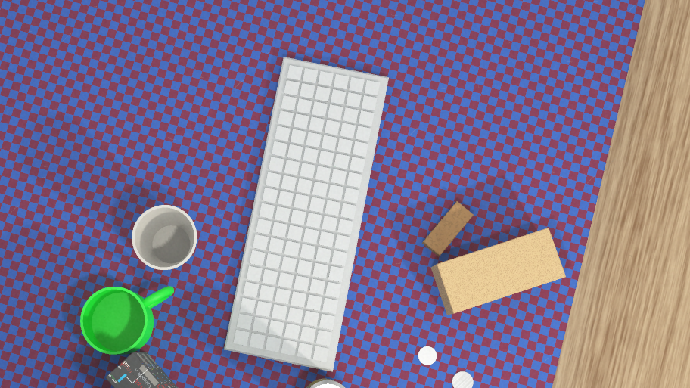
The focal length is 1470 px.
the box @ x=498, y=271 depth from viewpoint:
1.7 metres
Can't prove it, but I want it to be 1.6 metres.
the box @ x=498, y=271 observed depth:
1.7 metres
